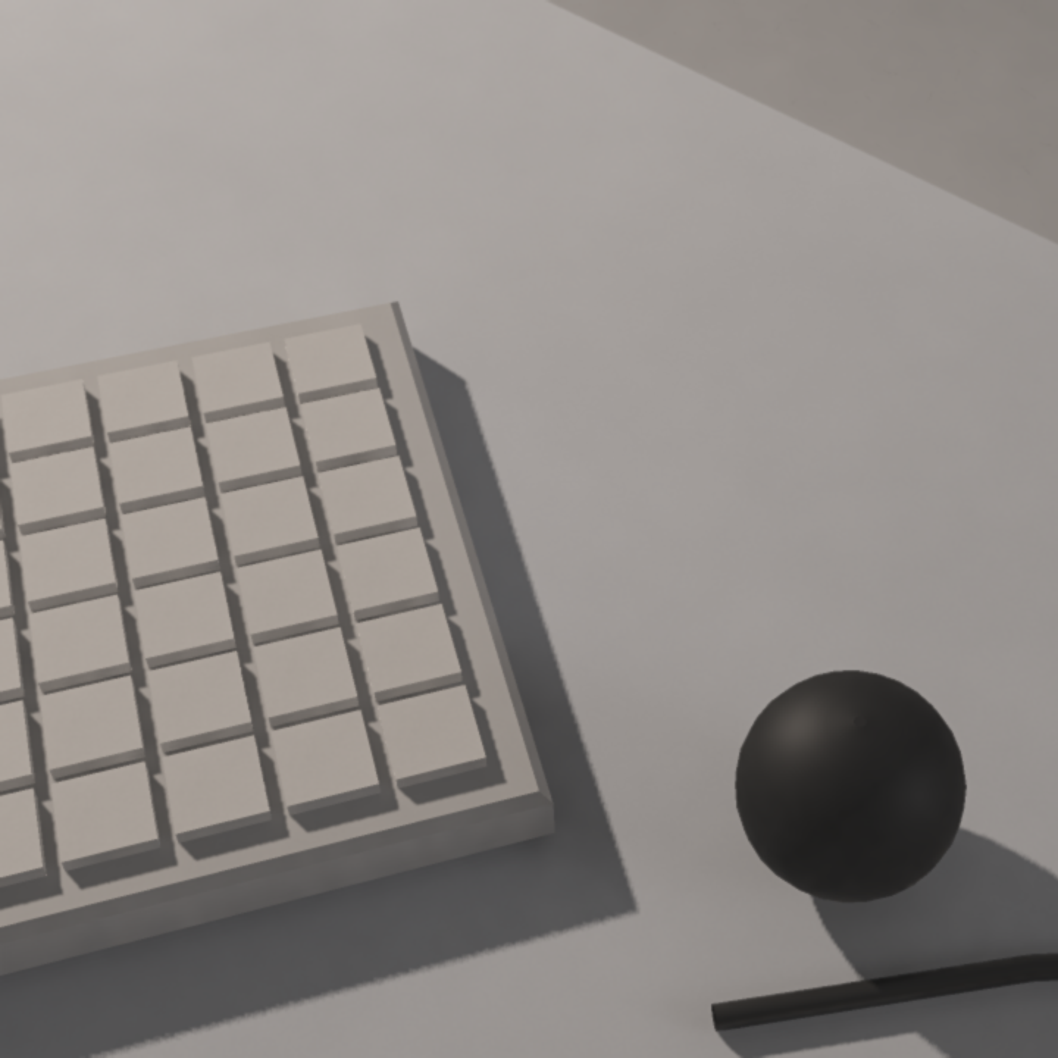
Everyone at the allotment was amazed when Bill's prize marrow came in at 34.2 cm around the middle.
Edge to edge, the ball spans 3.9 cm.
